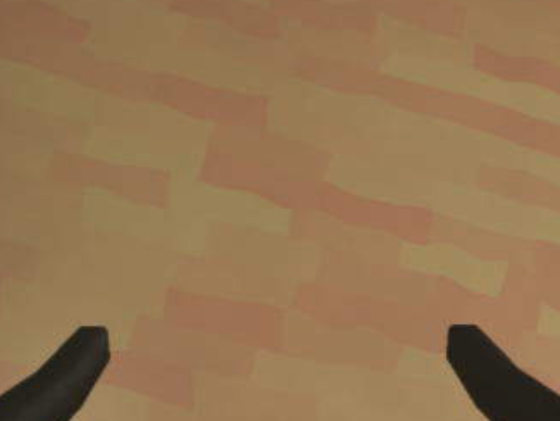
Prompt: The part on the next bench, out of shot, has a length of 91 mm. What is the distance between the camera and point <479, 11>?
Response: 434 mm

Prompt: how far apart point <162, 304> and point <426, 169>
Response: 165 mm

